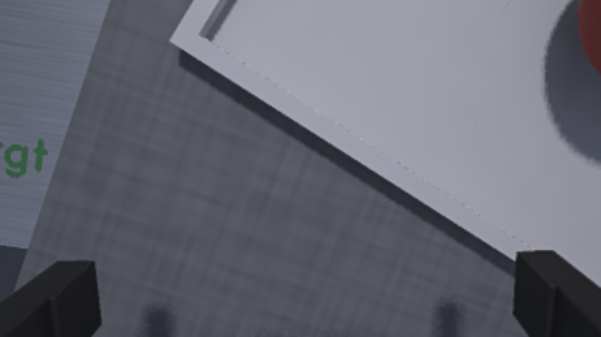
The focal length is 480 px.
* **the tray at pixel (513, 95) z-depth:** 189 millimeters
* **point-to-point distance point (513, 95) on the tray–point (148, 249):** 163 millimeters
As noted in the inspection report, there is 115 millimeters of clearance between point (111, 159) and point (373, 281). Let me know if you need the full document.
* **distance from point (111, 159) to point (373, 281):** 115 millimeters
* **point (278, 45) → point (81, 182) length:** 94 millimeters
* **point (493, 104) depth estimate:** 182 millimeters
